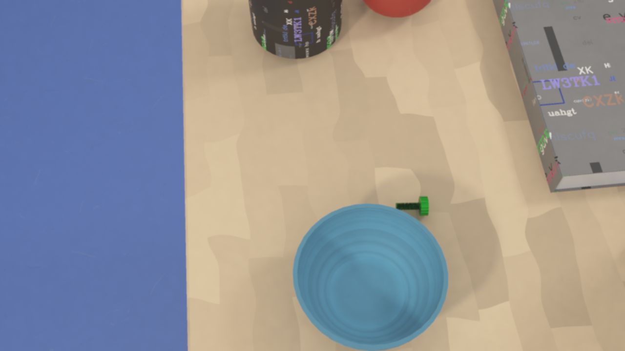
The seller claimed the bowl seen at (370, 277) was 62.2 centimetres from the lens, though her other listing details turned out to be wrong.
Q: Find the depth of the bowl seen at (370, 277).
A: Its depth is about 48.9 centimetres.
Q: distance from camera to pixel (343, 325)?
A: Roughly 46.9 centimetres.
